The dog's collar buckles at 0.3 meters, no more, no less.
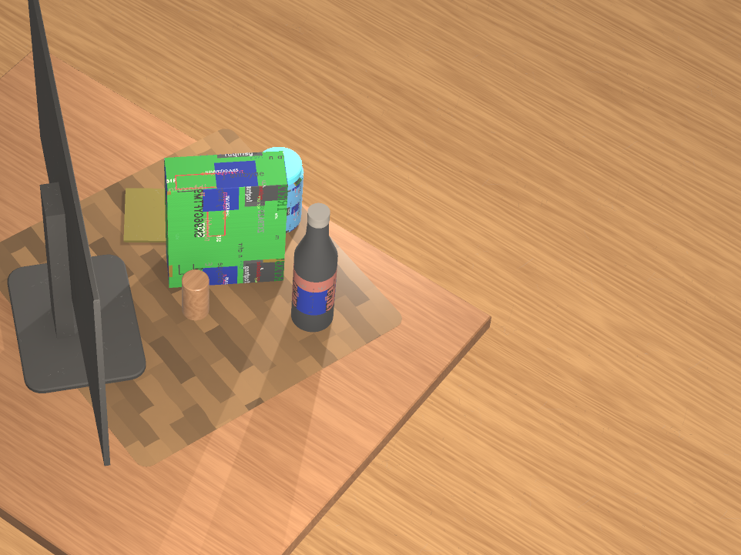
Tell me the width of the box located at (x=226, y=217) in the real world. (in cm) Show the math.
Depth ≈ 307.4 cm
Endpoints: (166, 222), (286, 215)
Size in the image = √((286 − 166)² + (222 − 215)²) = 120 px
Focal length ≈ 2230 px
Actual size = depth × size in the image / focal length = 307.4 × 120 / 2230 = 16.5 cm
